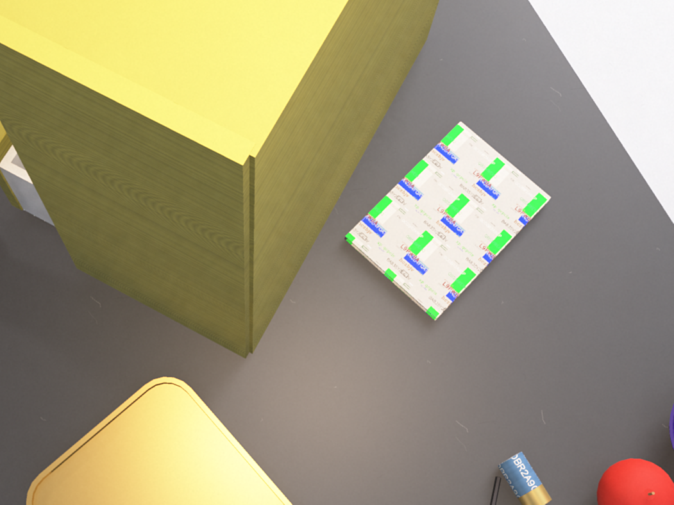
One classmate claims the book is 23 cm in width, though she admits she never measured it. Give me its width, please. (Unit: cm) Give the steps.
Depth: about 106.7 cm
Endpoints: (404, 177), (491, 260)
Size in pixels = sqrt((491 - 404)^2 + (260 - 177)^2) = 120 px
Focal length: about 1060 px
Actual size = depth * size in pixels / focal length = 106.7 * 120 / 1060 = 12.1 cm
